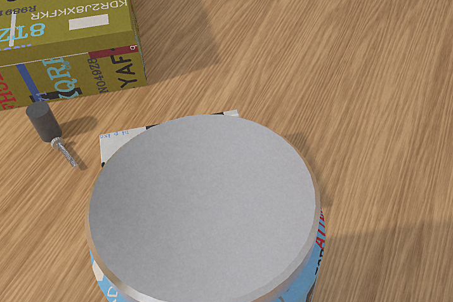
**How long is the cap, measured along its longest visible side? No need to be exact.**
3cm

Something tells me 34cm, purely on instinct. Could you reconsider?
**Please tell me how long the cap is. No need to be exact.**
3cm

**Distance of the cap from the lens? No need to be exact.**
33cm

